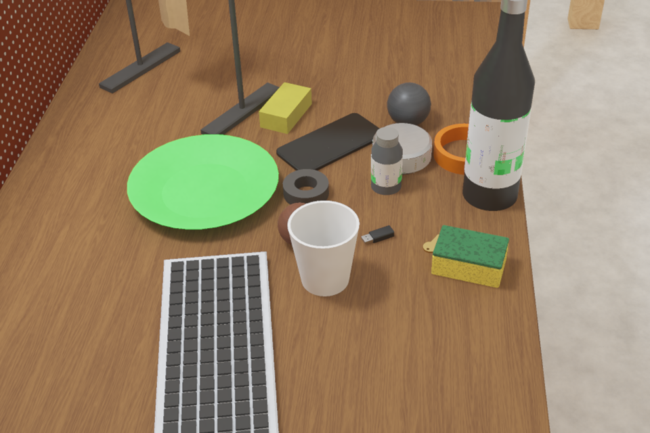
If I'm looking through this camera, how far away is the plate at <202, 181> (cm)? 127.3 cm
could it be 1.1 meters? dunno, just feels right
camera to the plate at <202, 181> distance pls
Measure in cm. 127.3 cm
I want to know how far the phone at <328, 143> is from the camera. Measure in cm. 132.9 cm
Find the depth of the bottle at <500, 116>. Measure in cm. 111.6 cm
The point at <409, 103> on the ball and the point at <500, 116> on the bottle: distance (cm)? 23 cm
